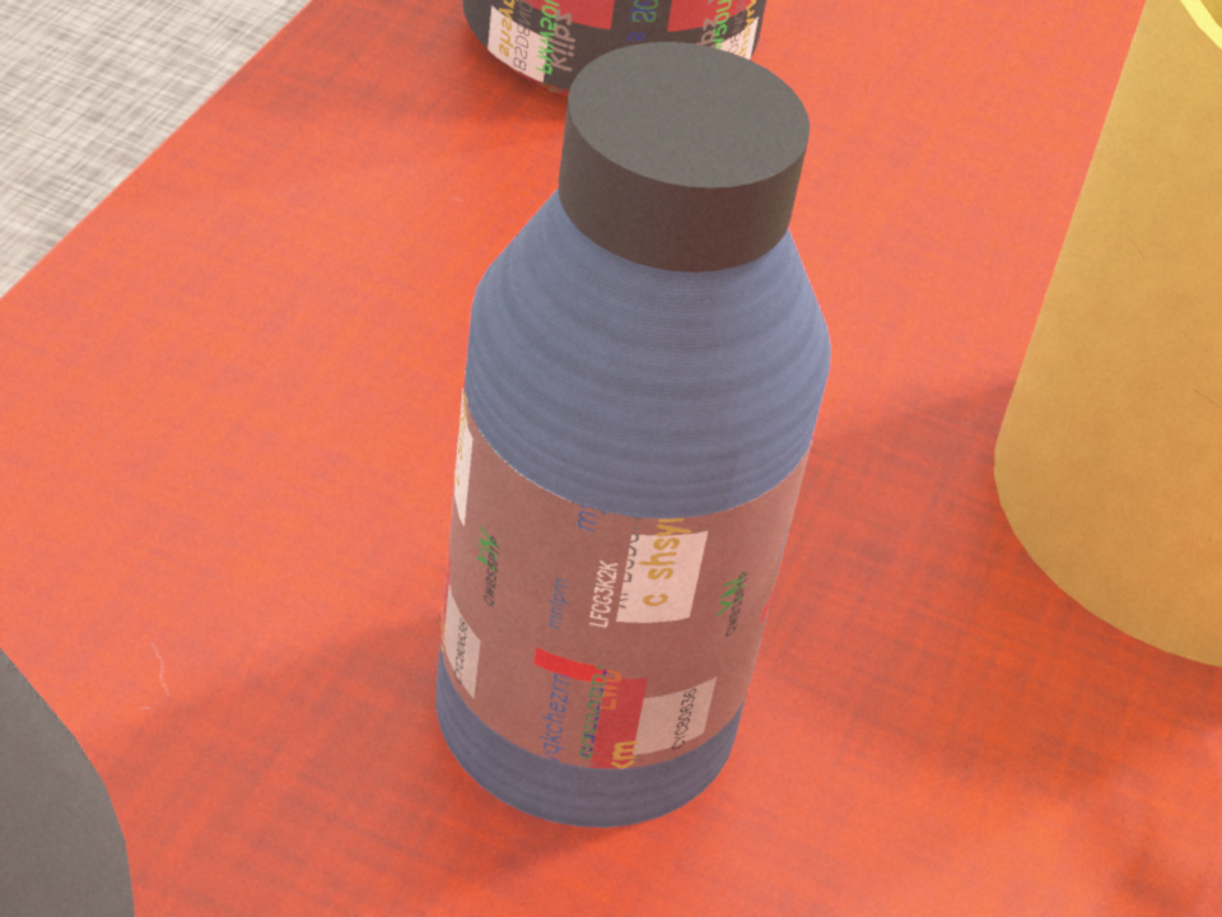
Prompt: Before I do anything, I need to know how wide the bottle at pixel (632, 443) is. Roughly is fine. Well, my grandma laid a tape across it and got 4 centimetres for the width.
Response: 4 centimetres.

